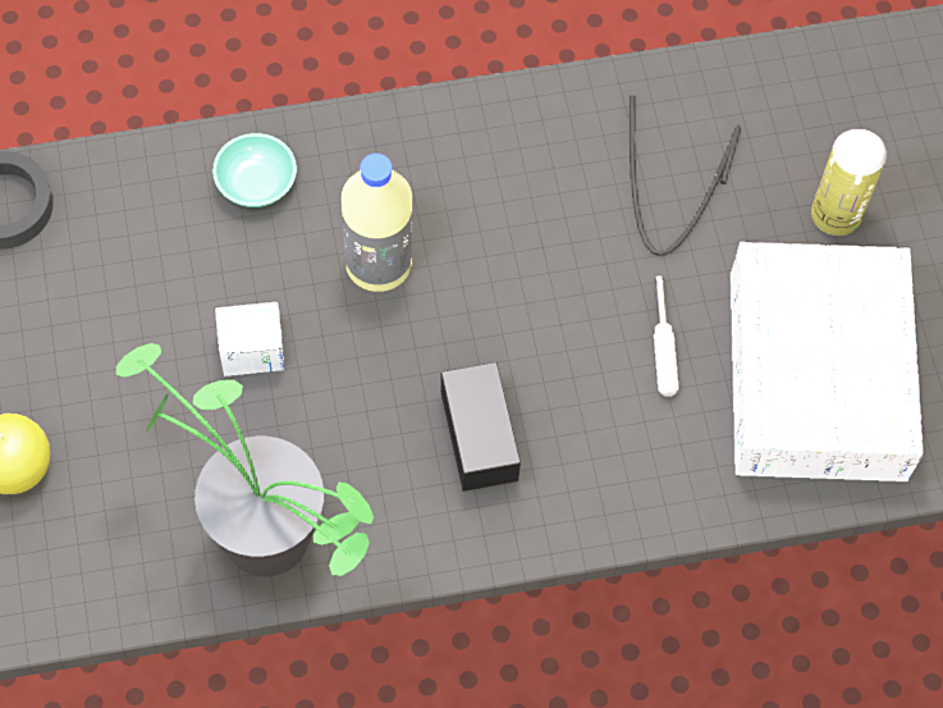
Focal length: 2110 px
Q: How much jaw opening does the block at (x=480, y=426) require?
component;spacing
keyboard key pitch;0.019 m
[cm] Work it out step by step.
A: Depth ~ 207.8 cm
Opposite edges: (449, 433), (509, 420)
Span in pixels = sqrt((509 - 449)**2 + (433 - 420)**2) = 61 px
Actual span = depth * span in pixels / focal length = 207.8 * 61 / 2110 = 6.0 cm
